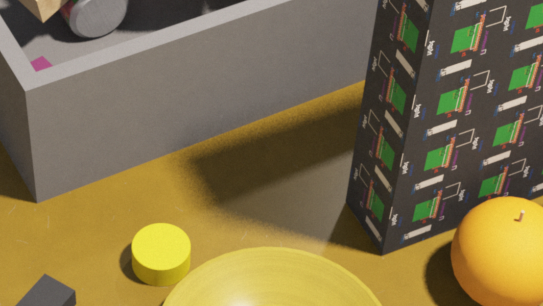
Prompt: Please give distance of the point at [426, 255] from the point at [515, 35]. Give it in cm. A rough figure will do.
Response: 20cm

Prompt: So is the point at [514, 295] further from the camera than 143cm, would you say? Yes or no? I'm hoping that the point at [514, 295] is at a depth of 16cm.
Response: no

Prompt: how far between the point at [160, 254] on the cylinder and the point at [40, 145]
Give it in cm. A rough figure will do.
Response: Approximately 12cm.

